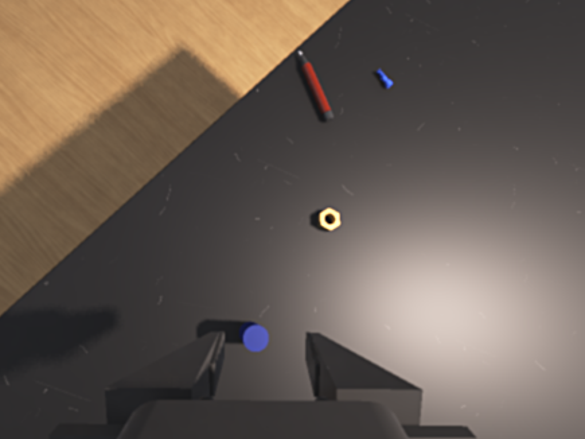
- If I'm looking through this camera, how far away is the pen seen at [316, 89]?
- I'd say 36.3 centimetres.
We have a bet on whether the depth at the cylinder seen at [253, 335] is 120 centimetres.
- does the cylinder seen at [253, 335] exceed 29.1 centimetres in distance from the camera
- No.
